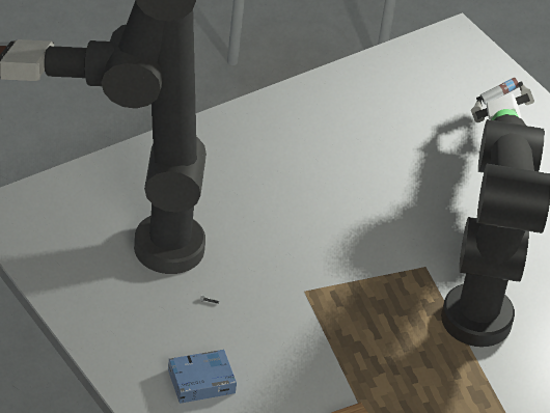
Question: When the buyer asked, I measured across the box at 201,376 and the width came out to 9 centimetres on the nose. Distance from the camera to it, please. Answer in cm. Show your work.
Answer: Real span = 9.0 cm (from the question)
Edges: (172, 381), (231, 370)
Span in the image = √((231 − 172)² + (381 − 370)²) = 60 px
Focal length ≈ 1950 px
Depth = focal length × real span ÷ span in the image = 1950 × 9.0 ÷ 60 = 292.5 cm
